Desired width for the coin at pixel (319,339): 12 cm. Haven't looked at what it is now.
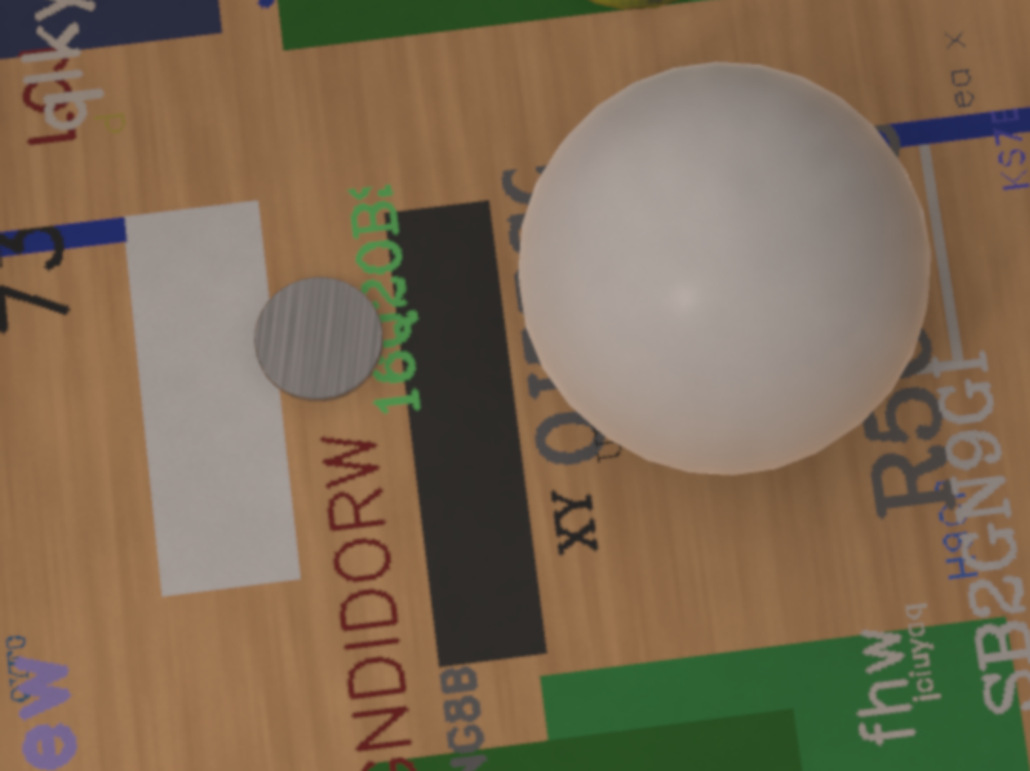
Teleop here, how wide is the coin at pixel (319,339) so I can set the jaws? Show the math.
Depth ≈ 77.8 cm
Endpoints: (254, 339), (382, 339)
Size in pixels = 382 − 254 = 128 px
Focal length ≈ 5340 px
Real size = depth × size in pixels ÷ focal length = 77.8 × 128 ÷ 5340 = 1.9 cm
